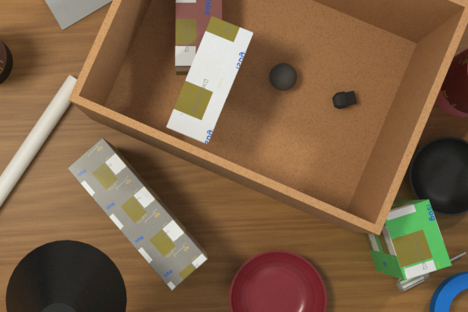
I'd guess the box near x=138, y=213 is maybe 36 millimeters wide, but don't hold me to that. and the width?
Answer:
63 millimeters
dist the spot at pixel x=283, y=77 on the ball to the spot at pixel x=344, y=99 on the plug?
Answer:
96 millimeters
